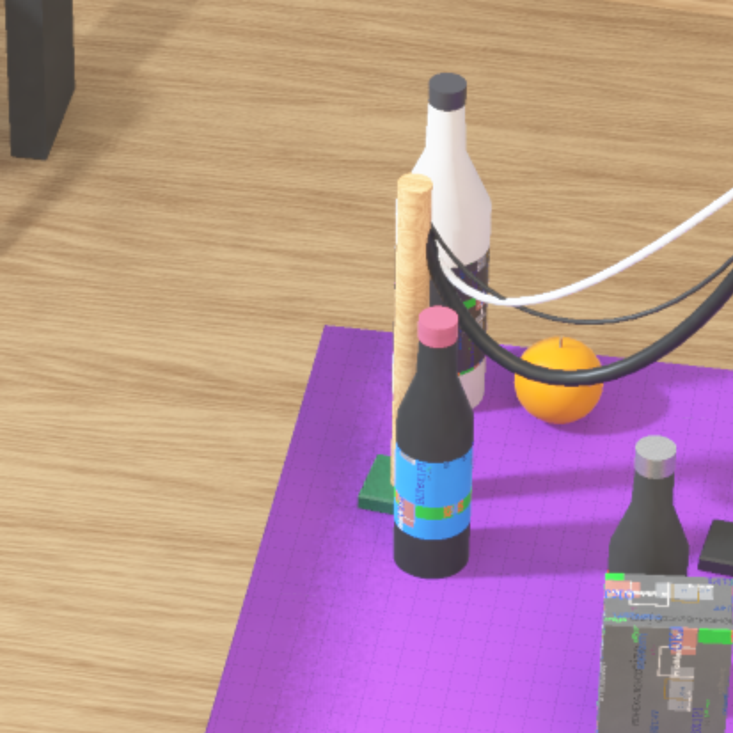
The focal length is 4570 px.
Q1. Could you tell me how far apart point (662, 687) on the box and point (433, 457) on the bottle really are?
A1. 0.3 m

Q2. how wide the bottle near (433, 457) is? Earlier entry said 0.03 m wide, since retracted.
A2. 0.06 m

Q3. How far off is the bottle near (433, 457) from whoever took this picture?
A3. 3.5 m

